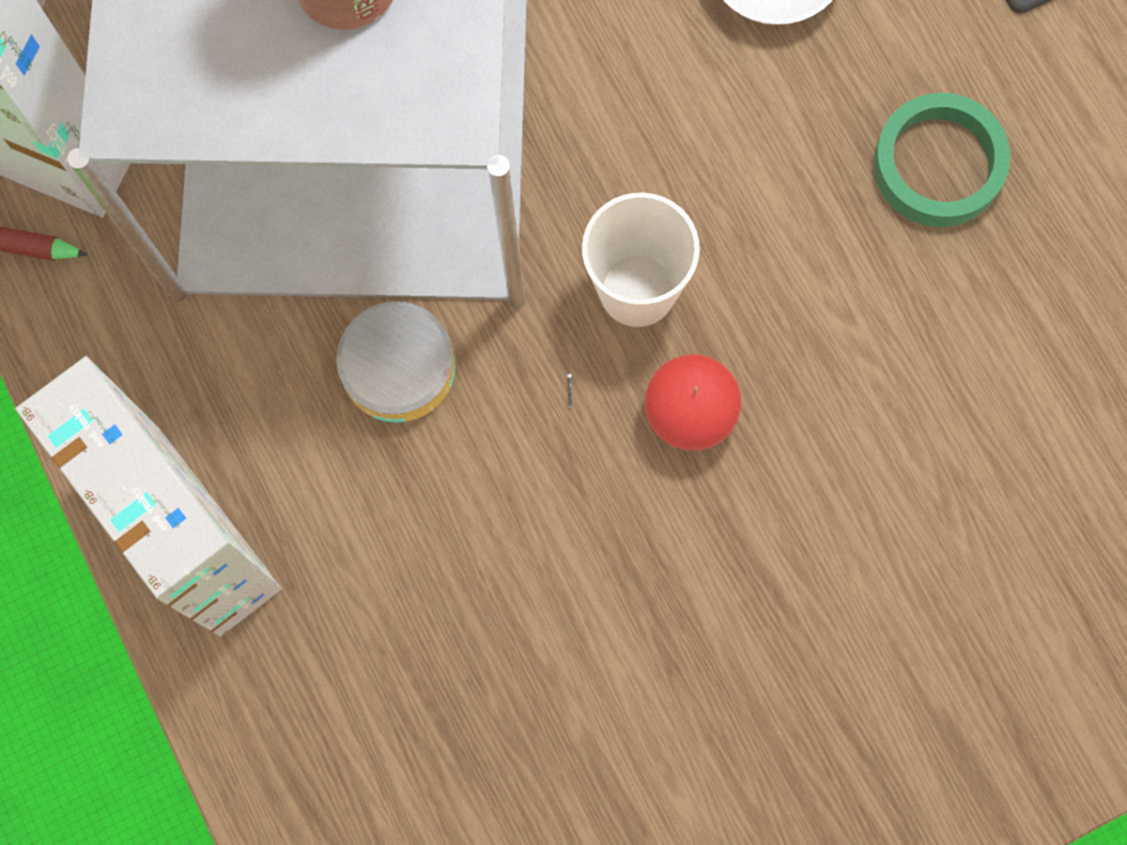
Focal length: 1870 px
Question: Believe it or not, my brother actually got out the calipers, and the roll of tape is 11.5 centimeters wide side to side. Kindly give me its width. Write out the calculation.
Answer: True size ≈ 11.5 cm (from the question)
No estimate is needed, so the answer is 11.5 cm.
